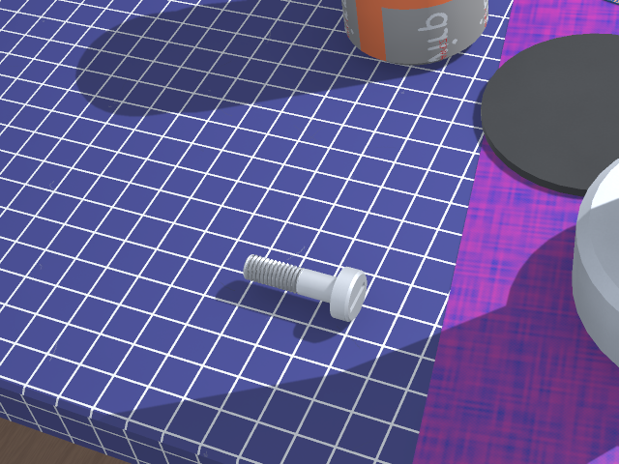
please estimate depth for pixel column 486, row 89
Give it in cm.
It's about 47.3cm away.

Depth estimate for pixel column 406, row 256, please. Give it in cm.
It's roughly 42.4cm from the lens.

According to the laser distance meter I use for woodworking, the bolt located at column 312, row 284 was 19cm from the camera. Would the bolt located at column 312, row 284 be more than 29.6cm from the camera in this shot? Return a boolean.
false

